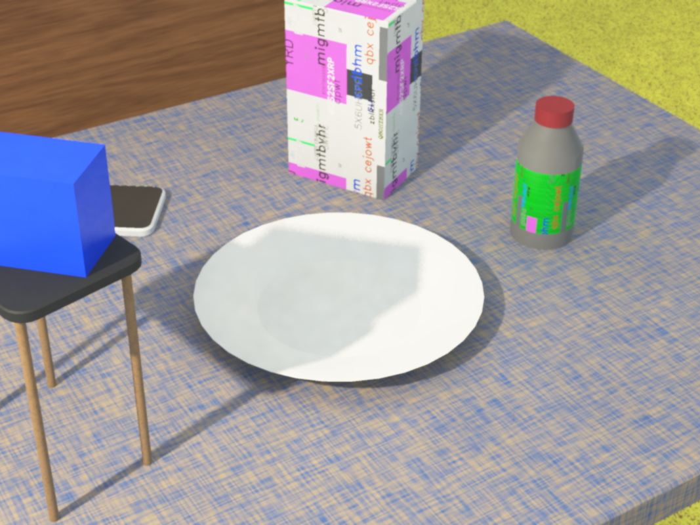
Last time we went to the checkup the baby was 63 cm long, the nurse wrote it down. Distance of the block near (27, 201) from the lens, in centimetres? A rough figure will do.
68
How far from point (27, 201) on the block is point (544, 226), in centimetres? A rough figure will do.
47
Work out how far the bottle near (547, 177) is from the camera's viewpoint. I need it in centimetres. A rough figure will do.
99
